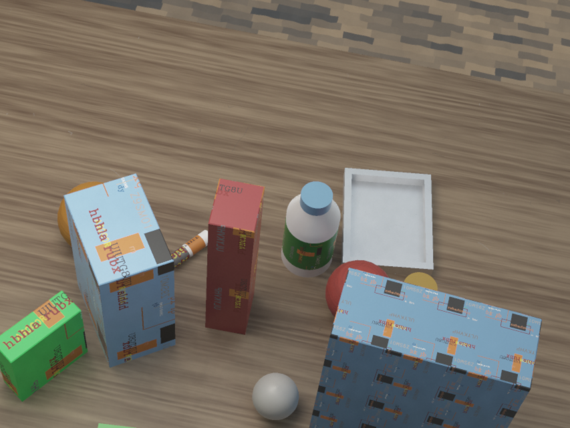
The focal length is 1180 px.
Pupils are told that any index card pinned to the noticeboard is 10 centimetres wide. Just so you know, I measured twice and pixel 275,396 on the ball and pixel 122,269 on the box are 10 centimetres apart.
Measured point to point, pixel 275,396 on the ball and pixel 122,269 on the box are 10 centimetres apart.
